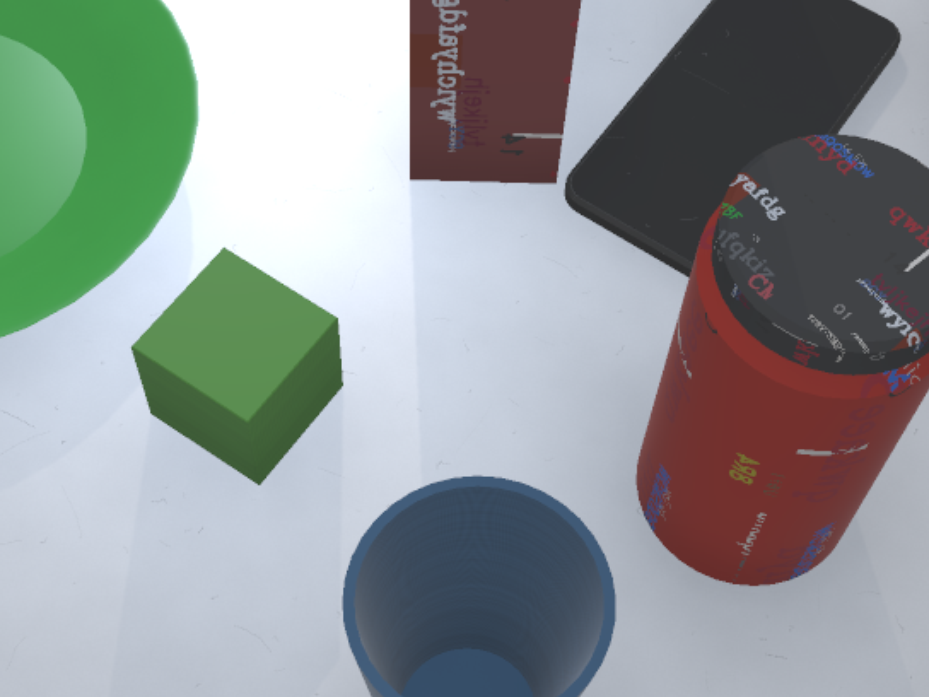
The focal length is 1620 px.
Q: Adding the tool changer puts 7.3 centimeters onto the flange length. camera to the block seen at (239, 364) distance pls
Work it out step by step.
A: Actual size ≈ 6.0 cm
Edge pixels: (171, 304), (311, 422)
Apparent size = √((311 − 171)² + (422 − 304)²) = 183 px
Distance from the camera = focal length × actual size ÷ apparent size = 1620 × 6.0 ÷ 183 = 53.1 cm
